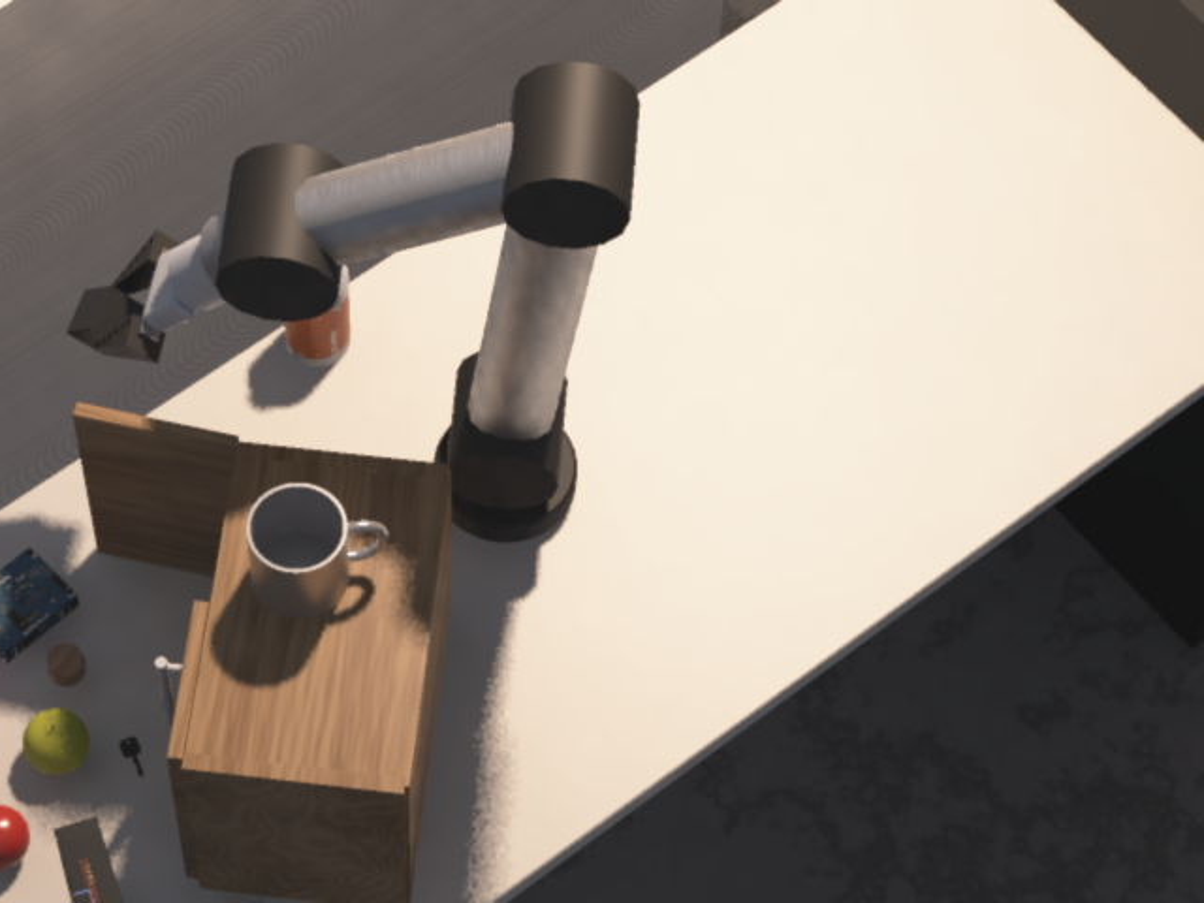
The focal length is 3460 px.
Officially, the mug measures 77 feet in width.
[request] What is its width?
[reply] About 0.4 feet, going by the photo. Is 77 feet a typo?
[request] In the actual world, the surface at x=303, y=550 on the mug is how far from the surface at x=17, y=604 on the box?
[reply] About 1.3 feet
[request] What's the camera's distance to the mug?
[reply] About 10.2 feet
